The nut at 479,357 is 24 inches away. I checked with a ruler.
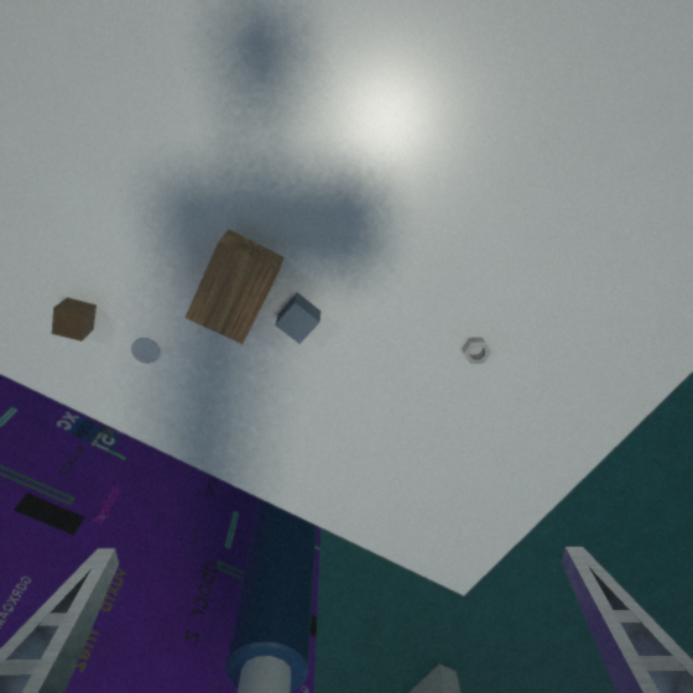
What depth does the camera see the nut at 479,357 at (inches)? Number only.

24

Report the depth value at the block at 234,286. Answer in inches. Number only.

20.7

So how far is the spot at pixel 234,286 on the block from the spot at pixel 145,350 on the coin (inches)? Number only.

6.2

